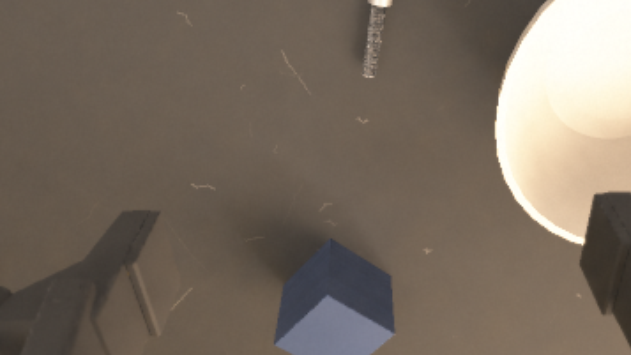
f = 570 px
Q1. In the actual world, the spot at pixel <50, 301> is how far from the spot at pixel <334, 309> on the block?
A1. 170 millimeters

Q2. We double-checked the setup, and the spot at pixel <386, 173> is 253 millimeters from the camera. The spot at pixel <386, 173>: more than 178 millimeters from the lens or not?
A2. yes

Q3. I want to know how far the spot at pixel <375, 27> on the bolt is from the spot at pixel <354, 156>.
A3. 61 millimeters

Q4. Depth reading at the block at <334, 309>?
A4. 247 millimeters

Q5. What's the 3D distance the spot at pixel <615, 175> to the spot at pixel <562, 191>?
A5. 28 millimeters

